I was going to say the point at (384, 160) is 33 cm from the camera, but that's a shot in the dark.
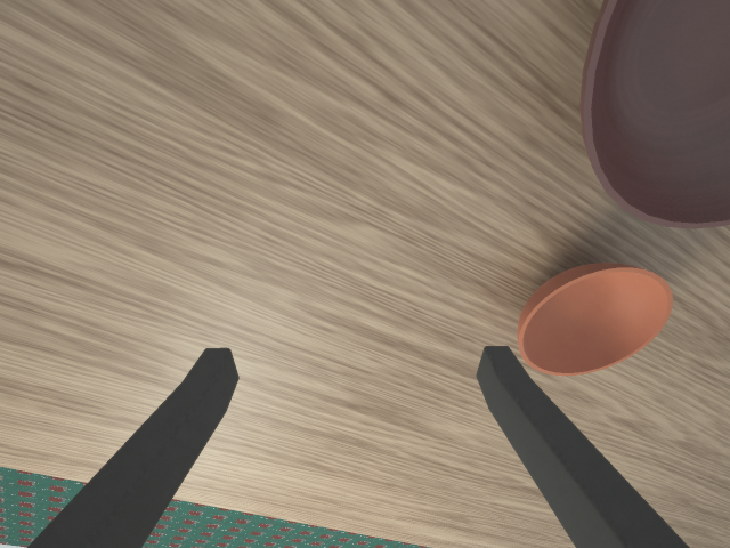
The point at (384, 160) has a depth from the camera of 18.6 cm.
